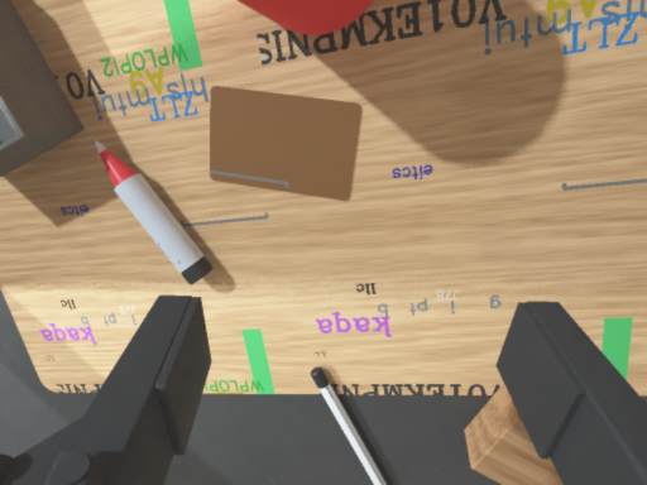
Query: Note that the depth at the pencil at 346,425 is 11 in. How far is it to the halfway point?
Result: 5.5 in.
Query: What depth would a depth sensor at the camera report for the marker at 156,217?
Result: 9.6 in.
